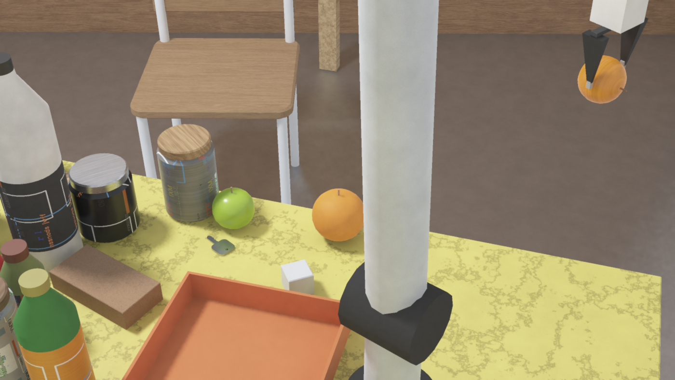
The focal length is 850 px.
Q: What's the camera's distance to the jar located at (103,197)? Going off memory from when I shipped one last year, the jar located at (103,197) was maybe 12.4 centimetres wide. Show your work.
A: Real span ≈ 8.6 cm
Endpoints: (73, 205), (134, 190)
Span in the image = √((134 − 73)² + (205 − 190)²) = 63 px
Distance = focal length × real span / span in the image = 850 × 8.6 / 63 = 116.0 cm
